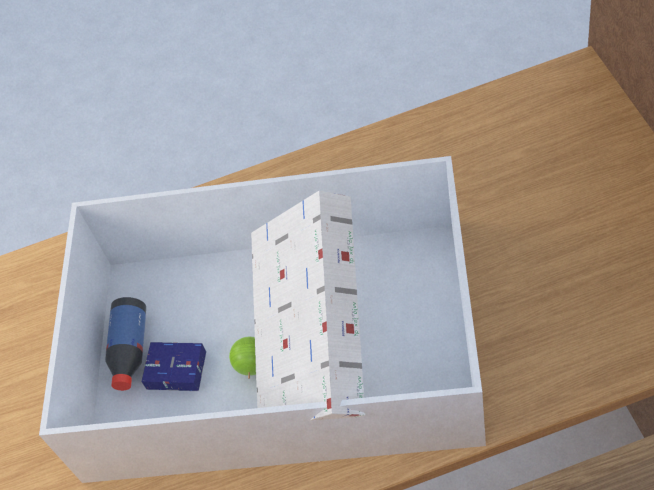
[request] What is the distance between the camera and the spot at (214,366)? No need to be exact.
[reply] about 1.6 m
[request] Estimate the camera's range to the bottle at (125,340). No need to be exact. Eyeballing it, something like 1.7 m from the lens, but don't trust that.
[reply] about 1.6 m
